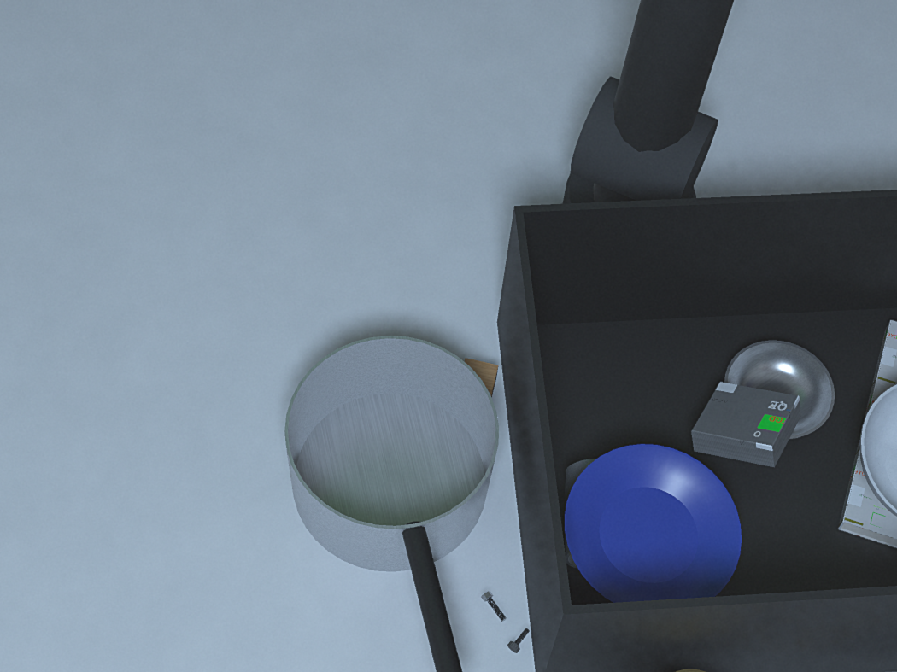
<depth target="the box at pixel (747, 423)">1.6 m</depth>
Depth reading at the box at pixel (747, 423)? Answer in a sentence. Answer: I'll go with the given 1.6 m.
